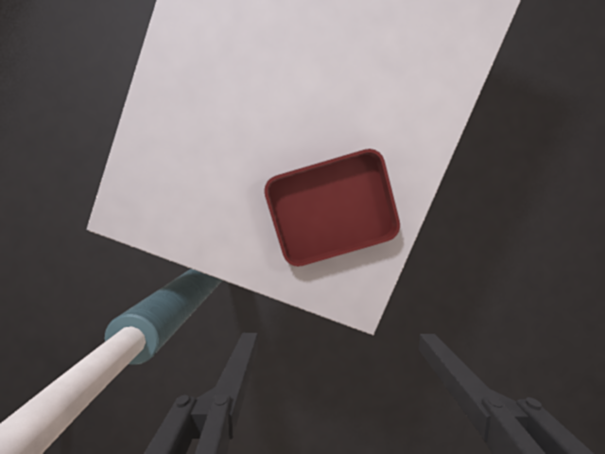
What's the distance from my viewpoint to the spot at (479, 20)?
40.5cm
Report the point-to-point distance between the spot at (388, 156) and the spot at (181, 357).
122.2cm
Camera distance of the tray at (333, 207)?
43cm
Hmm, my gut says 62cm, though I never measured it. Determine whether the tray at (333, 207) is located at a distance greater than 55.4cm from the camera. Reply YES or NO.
NO
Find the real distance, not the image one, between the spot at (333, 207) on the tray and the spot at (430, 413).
131.1cm
